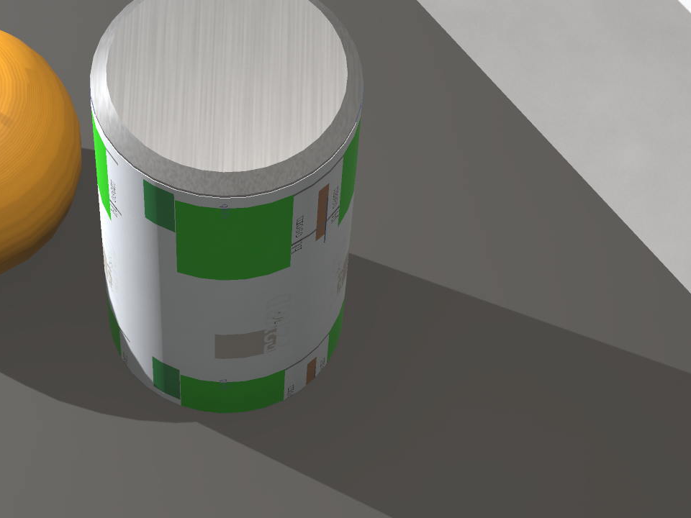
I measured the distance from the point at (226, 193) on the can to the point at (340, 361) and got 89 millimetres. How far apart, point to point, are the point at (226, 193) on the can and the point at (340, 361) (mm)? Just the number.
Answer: 89
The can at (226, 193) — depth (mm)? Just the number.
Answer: 407
